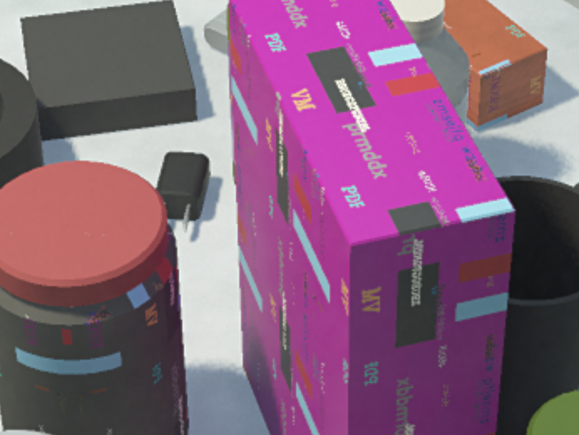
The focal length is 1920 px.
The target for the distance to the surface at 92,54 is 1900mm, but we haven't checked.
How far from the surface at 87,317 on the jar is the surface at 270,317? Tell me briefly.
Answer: approx 86mm
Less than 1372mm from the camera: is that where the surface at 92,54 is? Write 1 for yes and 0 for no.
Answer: 1
